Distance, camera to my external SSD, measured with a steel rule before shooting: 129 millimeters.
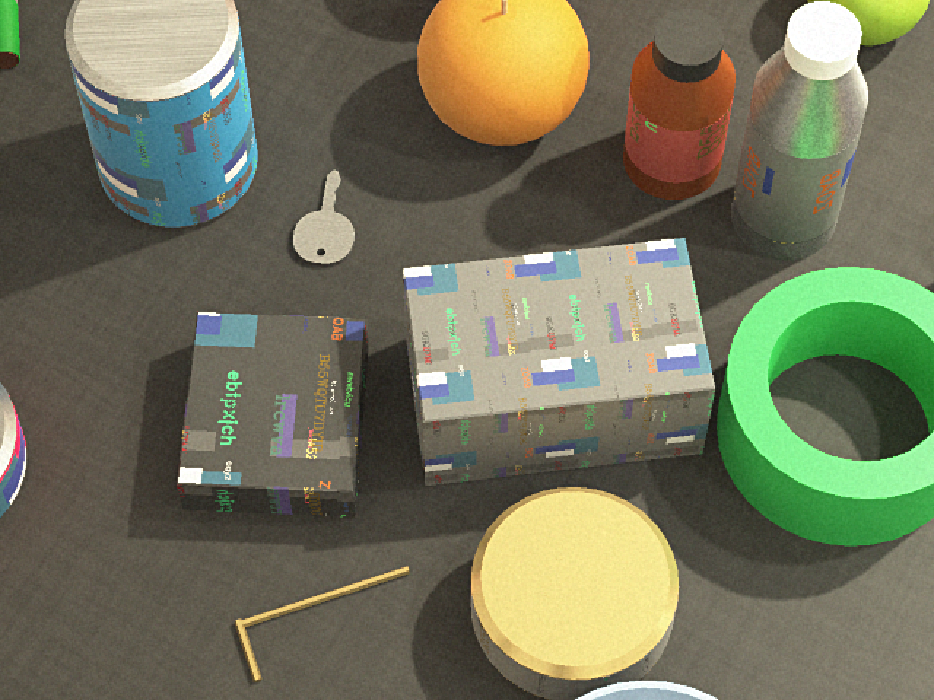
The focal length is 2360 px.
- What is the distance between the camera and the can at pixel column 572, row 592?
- 958 millimeters
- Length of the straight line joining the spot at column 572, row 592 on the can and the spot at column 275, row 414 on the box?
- 151 millimeters
